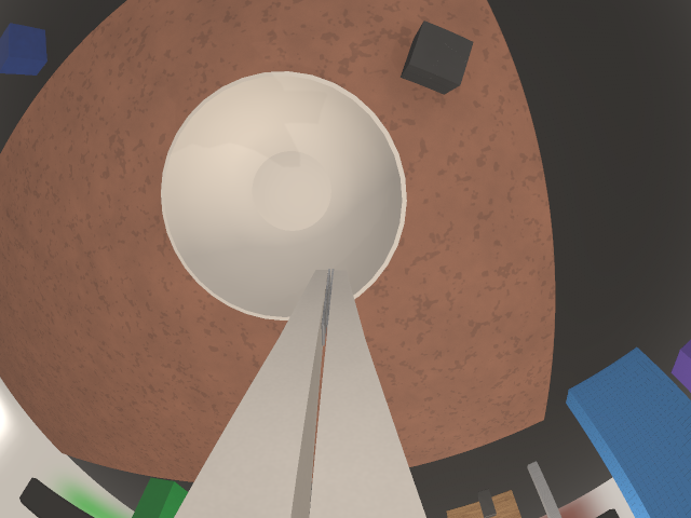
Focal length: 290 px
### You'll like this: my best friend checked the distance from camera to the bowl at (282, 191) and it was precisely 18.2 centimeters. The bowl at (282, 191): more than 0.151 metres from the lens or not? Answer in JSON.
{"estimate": true}

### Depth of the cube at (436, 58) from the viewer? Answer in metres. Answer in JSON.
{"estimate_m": 0.128}

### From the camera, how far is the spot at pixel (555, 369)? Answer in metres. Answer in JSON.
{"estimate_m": 0.861}

